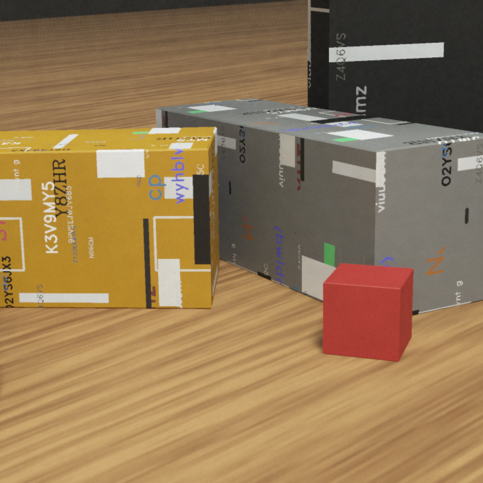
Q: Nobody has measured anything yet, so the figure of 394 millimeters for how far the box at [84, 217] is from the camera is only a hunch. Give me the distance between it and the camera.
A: 486 millimeters
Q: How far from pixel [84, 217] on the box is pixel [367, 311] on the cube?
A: 140 millimeters
